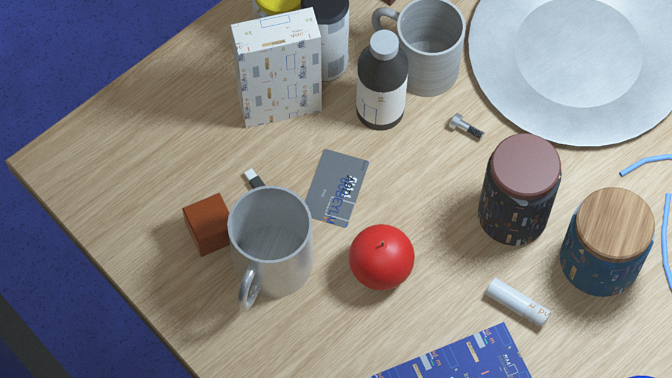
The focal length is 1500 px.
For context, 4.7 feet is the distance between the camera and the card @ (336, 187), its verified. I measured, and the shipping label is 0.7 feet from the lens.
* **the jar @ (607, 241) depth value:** 4.3 feet.
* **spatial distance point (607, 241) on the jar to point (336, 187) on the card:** 0.9 feet.
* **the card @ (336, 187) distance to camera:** 4.7 feet.
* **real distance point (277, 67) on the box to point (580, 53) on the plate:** 1.1 feet.
